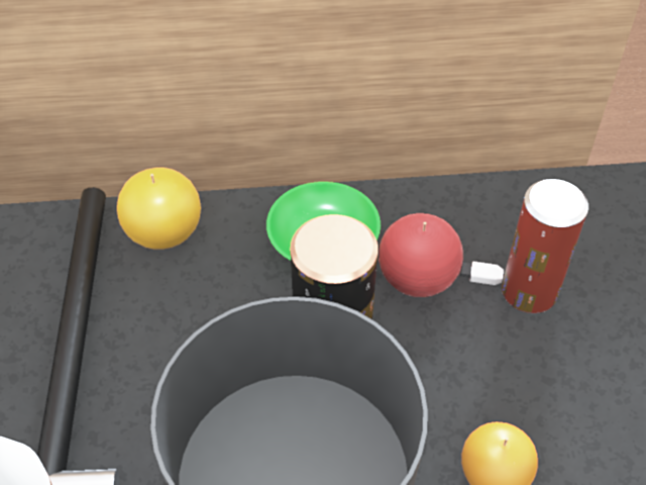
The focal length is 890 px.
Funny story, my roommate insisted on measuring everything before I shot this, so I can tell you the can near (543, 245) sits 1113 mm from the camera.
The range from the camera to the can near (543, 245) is 1113 mm.
